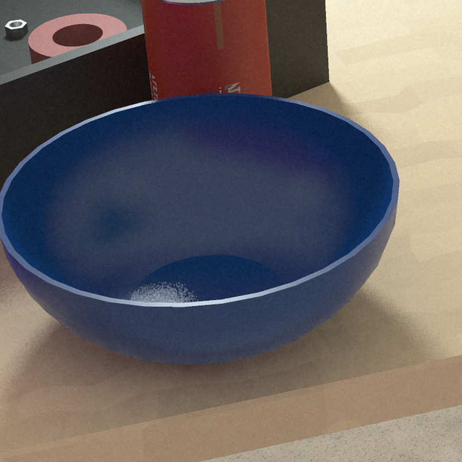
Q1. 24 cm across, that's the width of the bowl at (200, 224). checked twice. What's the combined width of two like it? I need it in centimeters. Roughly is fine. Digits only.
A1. 48

